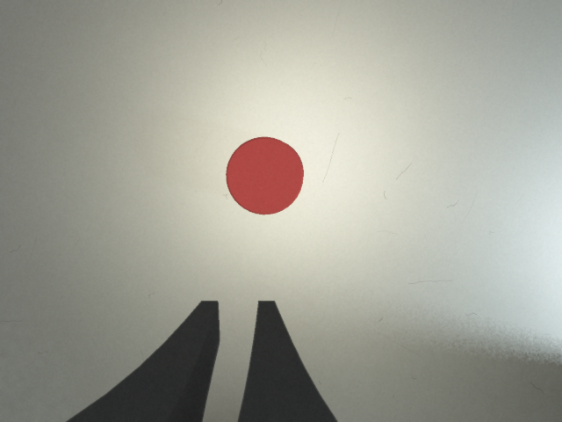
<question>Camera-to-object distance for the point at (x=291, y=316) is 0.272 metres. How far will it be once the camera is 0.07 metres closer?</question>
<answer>0.202 metres.</answer>
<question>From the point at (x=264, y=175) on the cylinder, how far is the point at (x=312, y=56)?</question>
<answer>About 0.075 metres.</answer>
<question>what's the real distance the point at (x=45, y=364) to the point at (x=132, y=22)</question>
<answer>About 0.197 metres.</answer>
